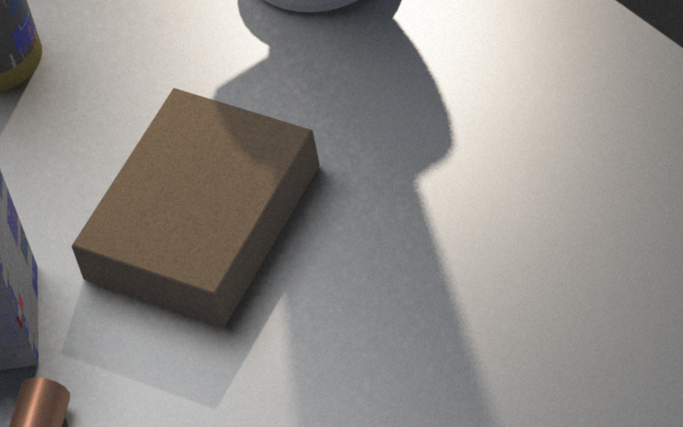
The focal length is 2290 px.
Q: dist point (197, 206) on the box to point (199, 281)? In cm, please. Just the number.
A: 5
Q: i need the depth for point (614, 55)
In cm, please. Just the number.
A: 133
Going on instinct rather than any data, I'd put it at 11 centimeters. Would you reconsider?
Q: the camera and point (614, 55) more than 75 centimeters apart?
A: Yes
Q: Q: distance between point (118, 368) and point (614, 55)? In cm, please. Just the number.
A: 34
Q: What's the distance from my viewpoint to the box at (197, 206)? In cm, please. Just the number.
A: 126
